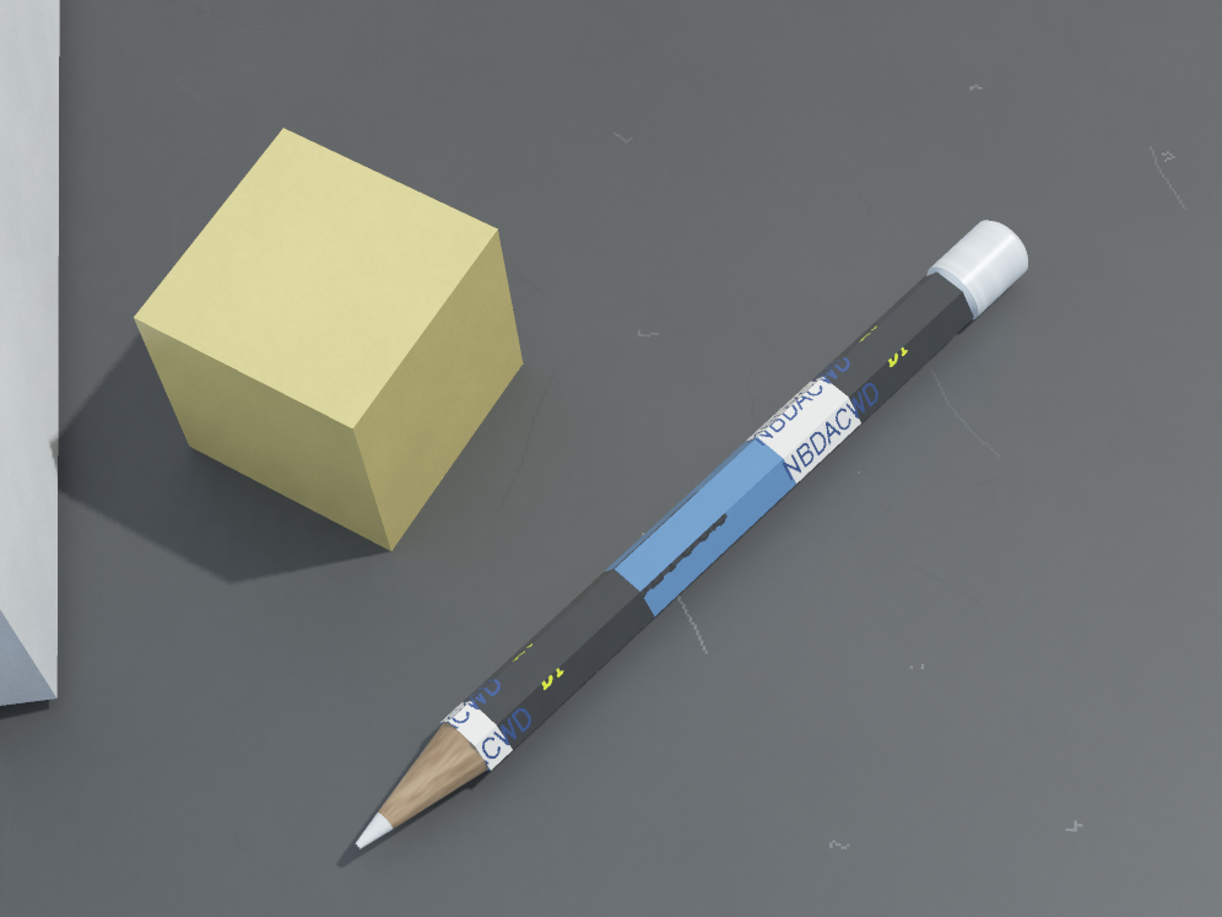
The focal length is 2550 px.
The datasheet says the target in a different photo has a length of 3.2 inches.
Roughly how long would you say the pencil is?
5.4 inches
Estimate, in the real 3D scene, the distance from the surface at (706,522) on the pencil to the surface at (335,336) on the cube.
2.4 inches
